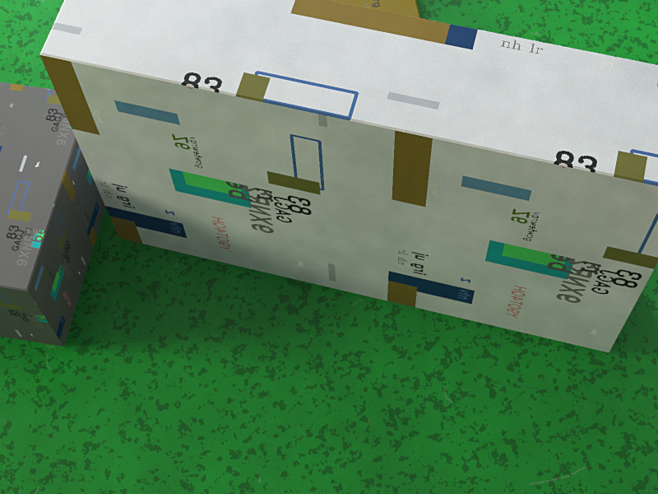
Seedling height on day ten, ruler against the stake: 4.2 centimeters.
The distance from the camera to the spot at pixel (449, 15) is 74.5 centimeters.
